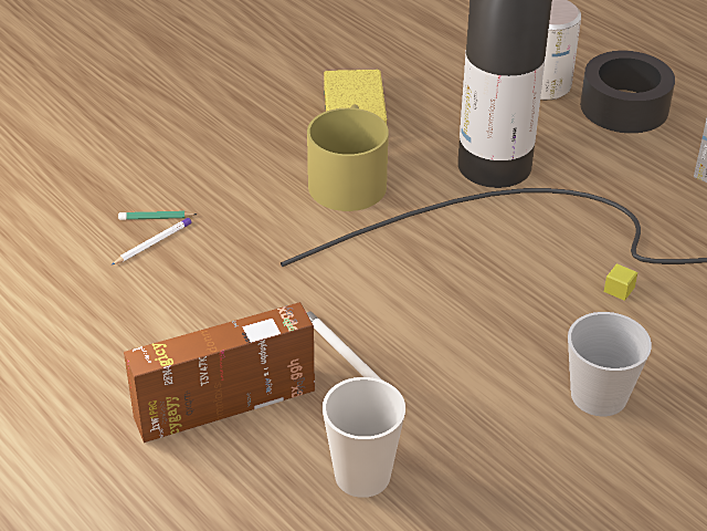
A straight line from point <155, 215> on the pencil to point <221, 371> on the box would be 0.32 m long.
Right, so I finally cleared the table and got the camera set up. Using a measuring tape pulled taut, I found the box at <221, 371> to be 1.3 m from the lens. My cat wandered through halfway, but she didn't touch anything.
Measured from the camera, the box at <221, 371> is 1.3 m away.
